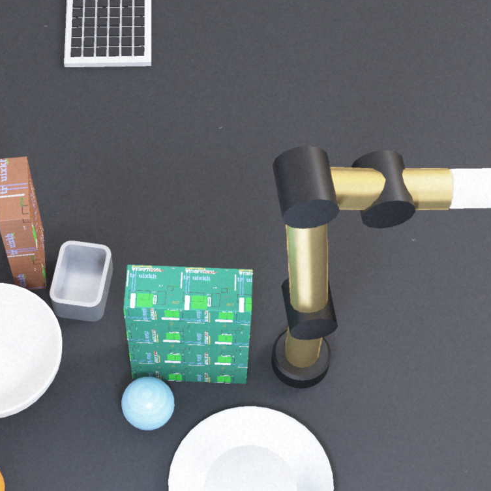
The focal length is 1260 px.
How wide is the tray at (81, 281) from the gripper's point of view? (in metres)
0.08
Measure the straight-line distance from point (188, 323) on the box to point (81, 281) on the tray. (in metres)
0.27
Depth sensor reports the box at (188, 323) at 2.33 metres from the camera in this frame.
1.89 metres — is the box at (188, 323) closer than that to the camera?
No.
